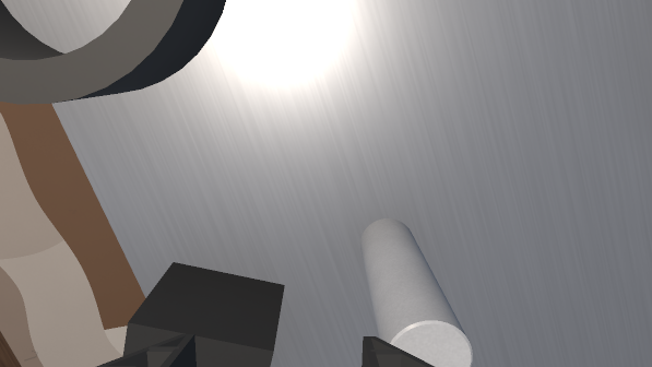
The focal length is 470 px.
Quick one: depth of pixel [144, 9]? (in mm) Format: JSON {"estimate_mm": 127}
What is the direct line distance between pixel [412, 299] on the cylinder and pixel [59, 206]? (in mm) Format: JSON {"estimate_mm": 148}
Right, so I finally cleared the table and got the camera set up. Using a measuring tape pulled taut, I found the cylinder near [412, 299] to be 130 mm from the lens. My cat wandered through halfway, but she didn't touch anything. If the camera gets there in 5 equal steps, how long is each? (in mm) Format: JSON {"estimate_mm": 26}
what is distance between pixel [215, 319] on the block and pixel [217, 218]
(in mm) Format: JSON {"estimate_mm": 45}
